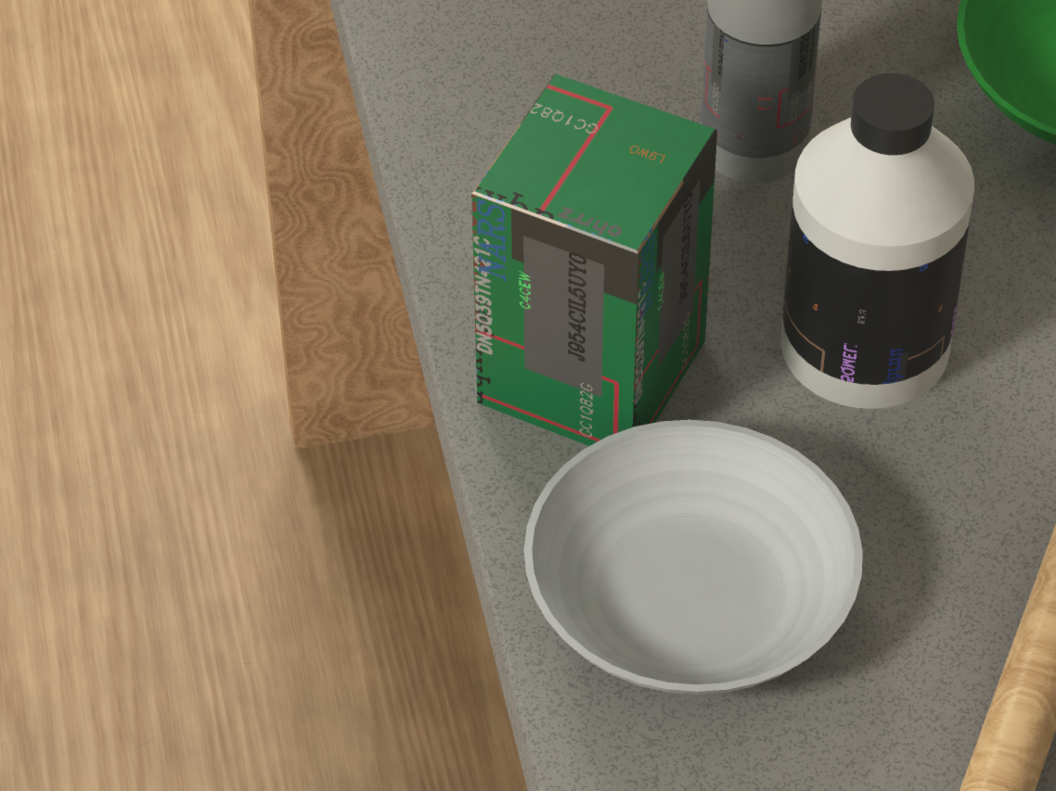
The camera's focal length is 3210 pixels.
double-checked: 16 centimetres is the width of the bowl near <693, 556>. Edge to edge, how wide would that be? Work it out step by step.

True span = 16.0 cm, as given
There's nothing to calculate: the width is 16.0 cm.
